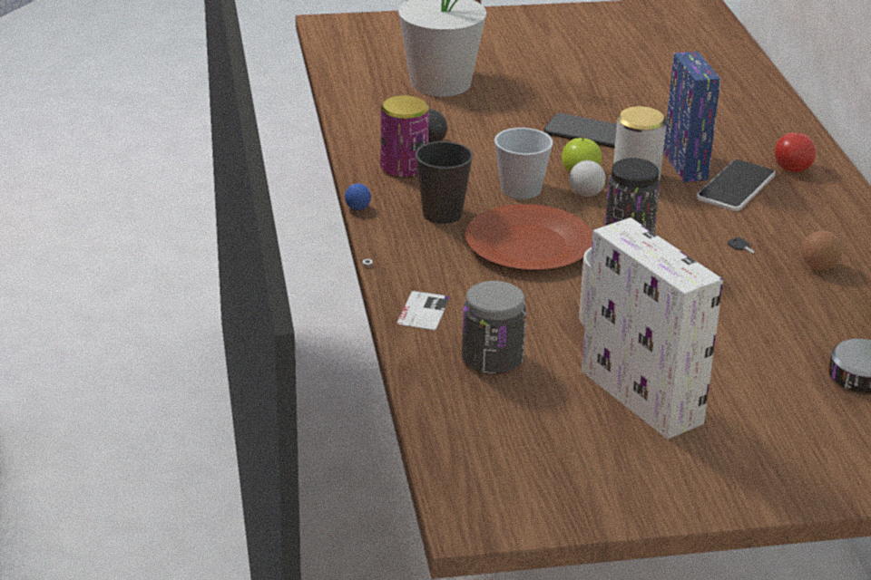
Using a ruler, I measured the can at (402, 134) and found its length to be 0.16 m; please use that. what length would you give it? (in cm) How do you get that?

True size = 16.0 cm (from the question)
No estimate is needed, so the answer is 16.0 cm.
